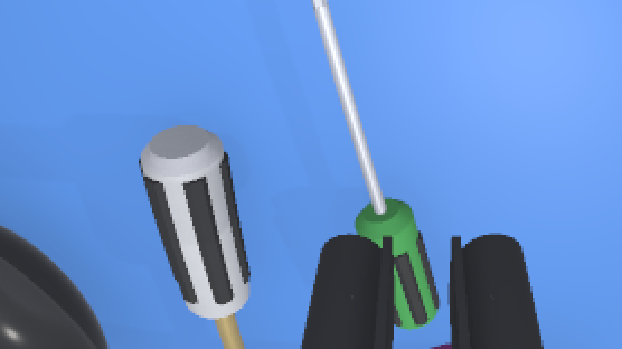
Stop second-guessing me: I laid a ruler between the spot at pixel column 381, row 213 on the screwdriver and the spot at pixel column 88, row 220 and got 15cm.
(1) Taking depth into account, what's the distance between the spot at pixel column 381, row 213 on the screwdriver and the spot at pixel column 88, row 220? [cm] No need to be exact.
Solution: 15cm
